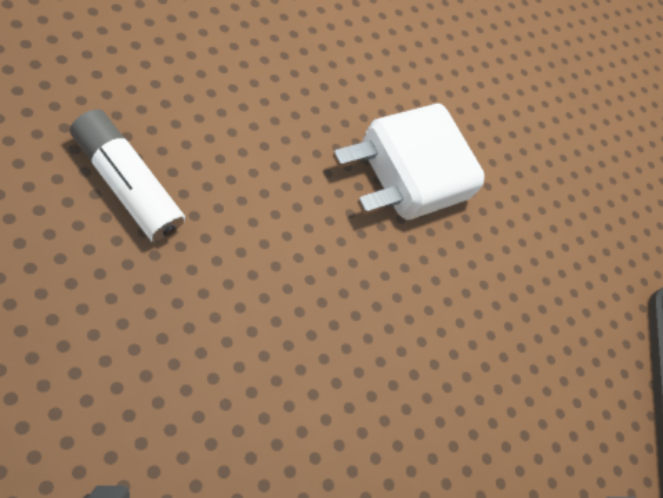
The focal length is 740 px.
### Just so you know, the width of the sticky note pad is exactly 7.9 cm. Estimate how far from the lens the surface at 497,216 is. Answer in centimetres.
approximately 31.9 cm

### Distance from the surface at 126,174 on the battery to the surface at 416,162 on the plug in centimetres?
approximately 10.9 cm

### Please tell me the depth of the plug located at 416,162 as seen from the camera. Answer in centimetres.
approximately 29.2 cm

